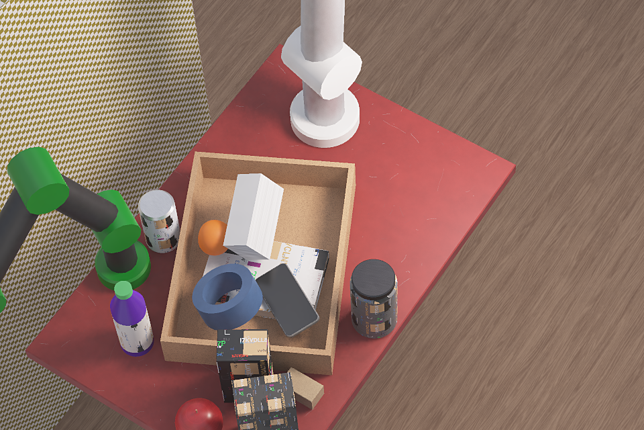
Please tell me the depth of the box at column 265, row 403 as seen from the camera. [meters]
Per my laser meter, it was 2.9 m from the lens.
2.9 m
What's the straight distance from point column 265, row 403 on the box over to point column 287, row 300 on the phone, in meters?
0.3 m
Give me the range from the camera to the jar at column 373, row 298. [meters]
3 m
